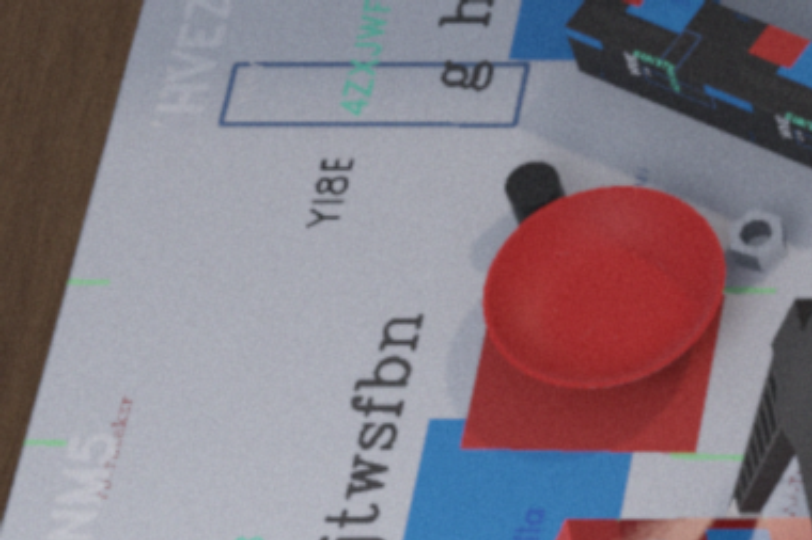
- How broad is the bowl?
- Approximately 0.12 m.
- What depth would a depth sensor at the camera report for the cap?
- Approximately 2.43 m.
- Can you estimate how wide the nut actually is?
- Approximately 0.03 m.
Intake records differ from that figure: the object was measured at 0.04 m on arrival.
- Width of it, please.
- 0.04 m.
